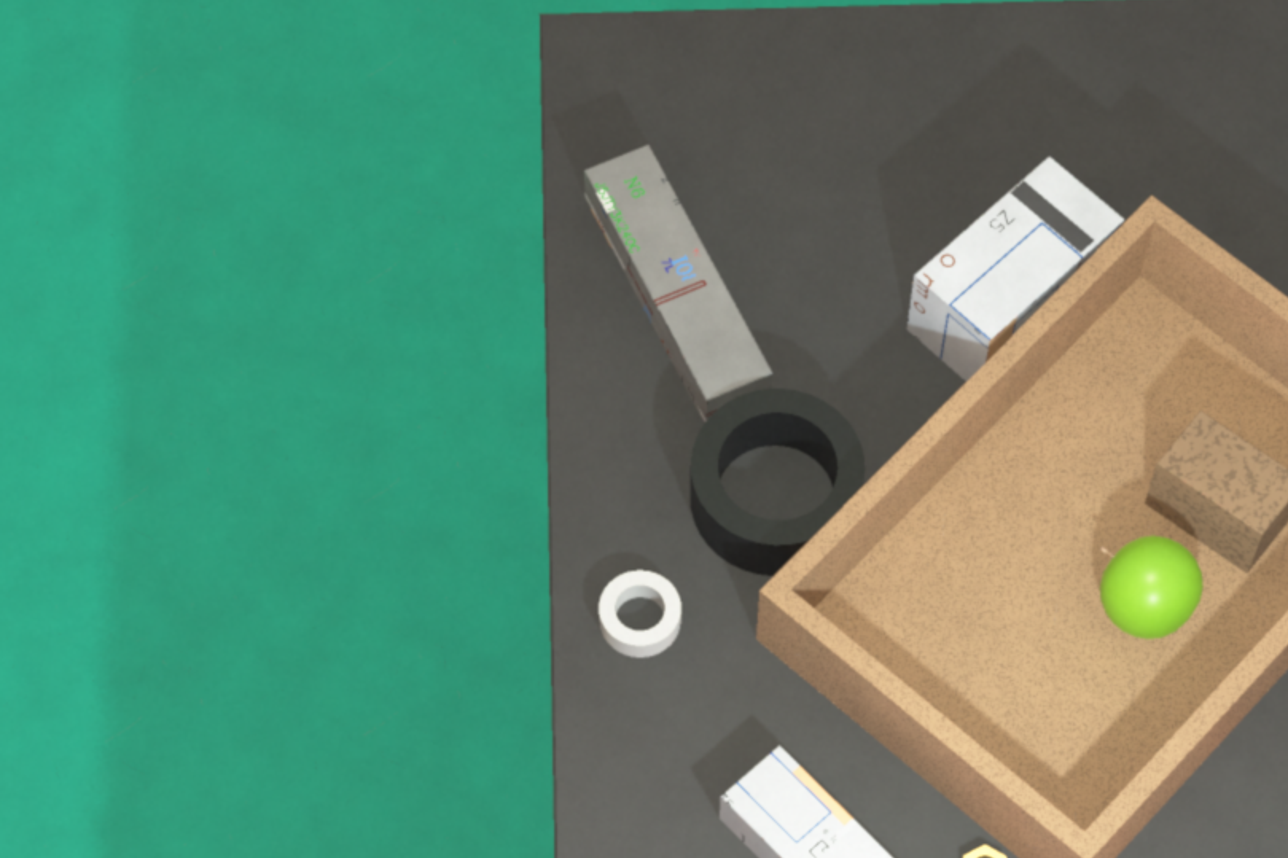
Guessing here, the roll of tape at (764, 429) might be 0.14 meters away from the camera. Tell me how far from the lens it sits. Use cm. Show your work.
True size ≈ 11.7 cm
Edge pixels: (702, 535), (832, 406)
Apparent size = √((832 − 702)² + (535 − 406)²) = 183 px
Focal length ≈ 3450 px
Depth = focal length × true size ÷ apparent size = 3450 × 11.7 ÷ 183 = 220.6 cm
